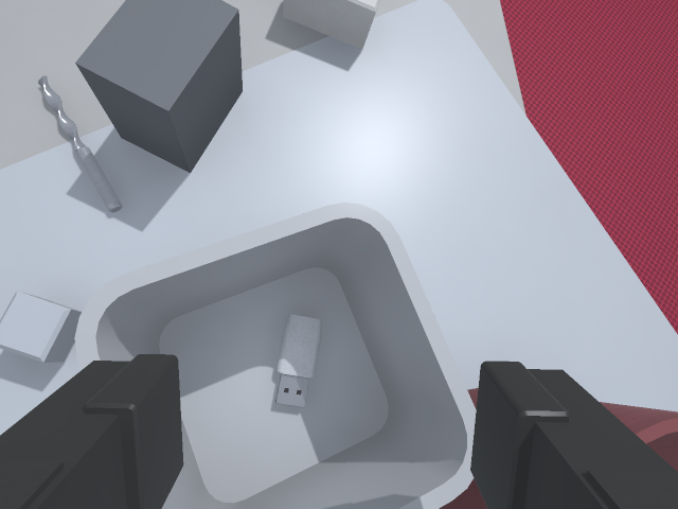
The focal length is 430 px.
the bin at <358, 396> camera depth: 7.5 in
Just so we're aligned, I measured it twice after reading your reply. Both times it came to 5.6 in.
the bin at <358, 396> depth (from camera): 5.6 in
